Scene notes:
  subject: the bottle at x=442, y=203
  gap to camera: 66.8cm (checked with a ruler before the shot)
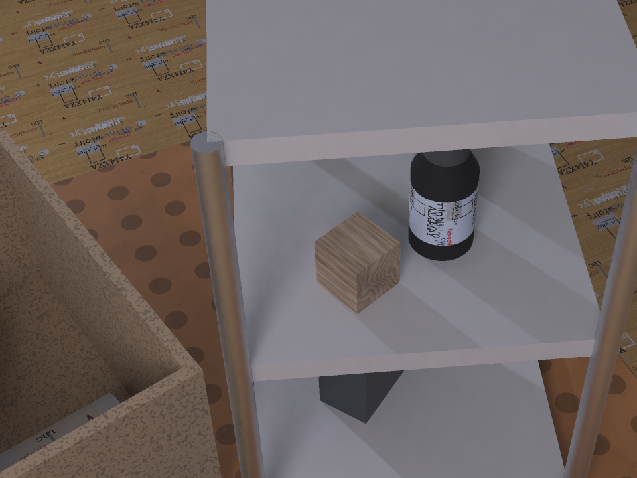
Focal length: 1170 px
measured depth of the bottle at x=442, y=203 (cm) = 66.8
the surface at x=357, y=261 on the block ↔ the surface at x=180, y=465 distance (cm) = 18.9
